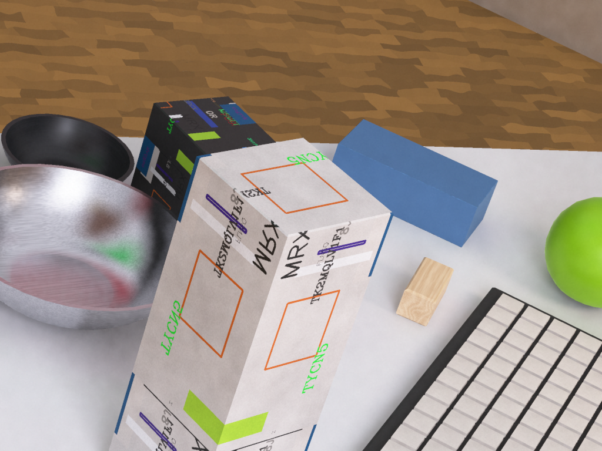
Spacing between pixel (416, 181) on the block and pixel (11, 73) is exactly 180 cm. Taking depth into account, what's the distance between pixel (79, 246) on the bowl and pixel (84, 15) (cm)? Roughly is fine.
Approximately 214 cm

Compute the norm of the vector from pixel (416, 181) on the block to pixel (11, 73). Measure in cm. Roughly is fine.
180 cm

